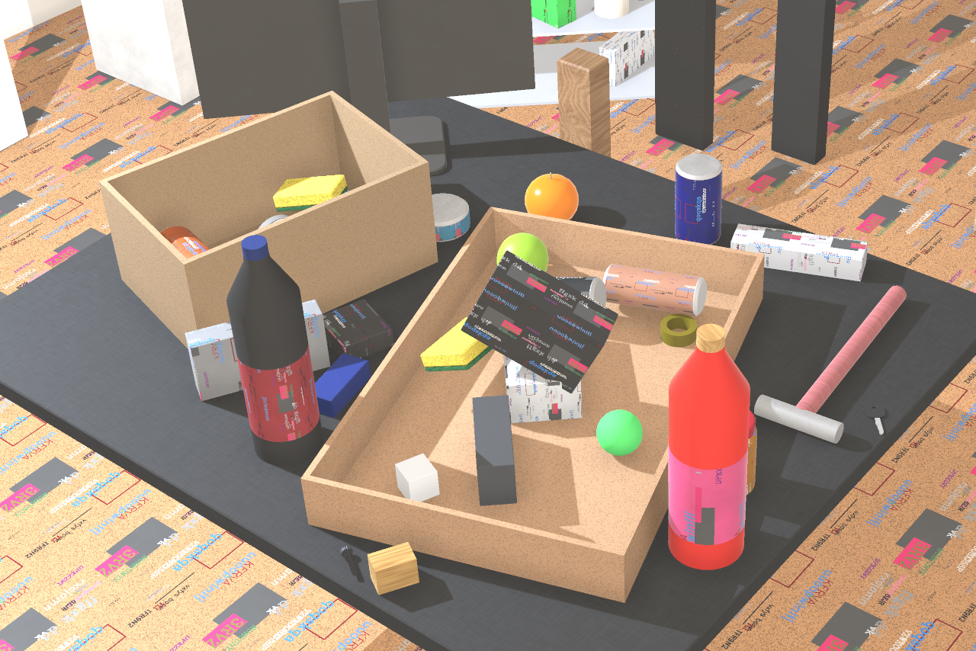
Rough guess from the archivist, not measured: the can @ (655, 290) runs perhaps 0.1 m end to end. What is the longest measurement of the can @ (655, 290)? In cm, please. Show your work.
Depth ~ 233.0 cm
Endpoints: (603, 282), (705, 297)
Size in the image = sqrt((705 - 603)**2 + (297 - 282)**2) = 103 px
Focal length ~ 1730 px
Physical size = depth * size in the image / focal length = 233.0 * 103 / 1730 = 13.9 cm
